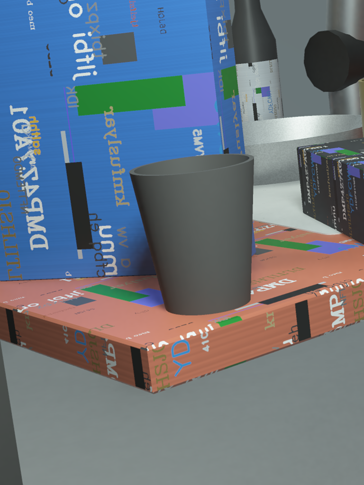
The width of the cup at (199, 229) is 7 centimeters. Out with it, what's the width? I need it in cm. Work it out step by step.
Real size: about 7.0 cm (as stated)
No estimate is needed, so the answer is 7.0 cm.
